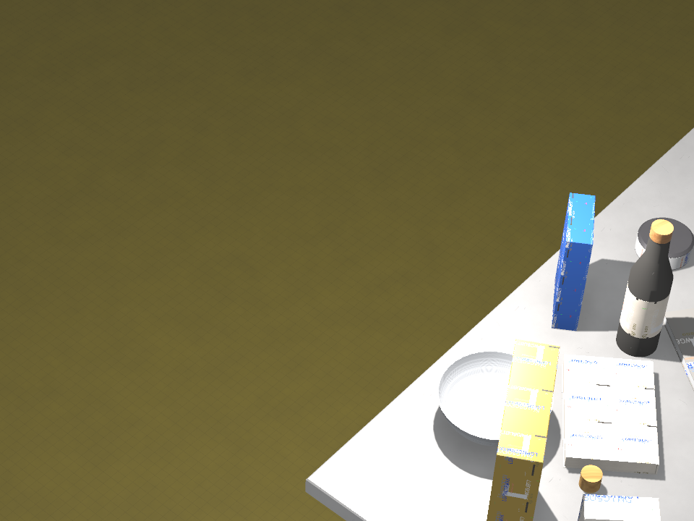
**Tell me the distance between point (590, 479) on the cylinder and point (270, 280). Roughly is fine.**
The vector from point (590, 479) on the cylinder to point (270, 280) has a length of 5 feet.

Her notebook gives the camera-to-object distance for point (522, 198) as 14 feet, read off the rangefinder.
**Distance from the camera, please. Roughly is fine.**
The distance from the camera to point (522, 198) is 14 feet.

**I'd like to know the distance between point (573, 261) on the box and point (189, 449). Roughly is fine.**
Taking depth into account, point (573, 261) on the box and point (189, 449) are 4 feet apart.

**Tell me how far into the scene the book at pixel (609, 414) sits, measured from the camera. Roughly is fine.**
The camera is separated from the book at pixel (609, 414) by 9 feet.

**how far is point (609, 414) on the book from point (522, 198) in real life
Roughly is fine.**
Measured in 3D, the distance from point (609, 414) on the book to point (522, 198) is 5 feet.

